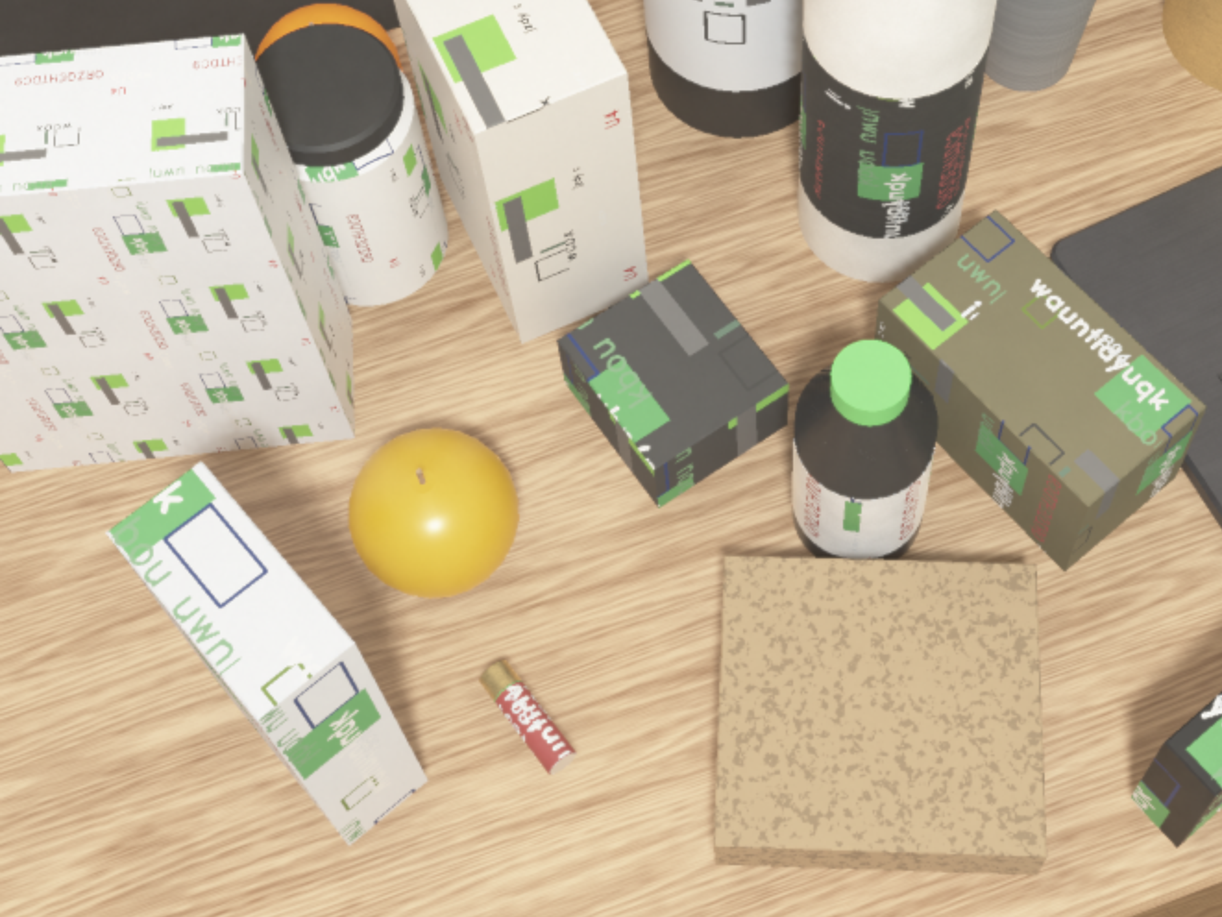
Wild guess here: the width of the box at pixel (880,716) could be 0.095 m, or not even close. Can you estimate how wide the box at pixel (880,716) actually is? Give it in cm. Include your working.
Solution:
Depth: about 82.4 cm
Endpoints: (719, 710), (1040, 719)
Apparent size = sqrt((1040 - 719)^2 + (719 - 710)^2) = 321 px
Focal length: about 2070 px
Real size = depth * apparent size / focal length = 82.4 * 321 / 2070 = 12.8 cm
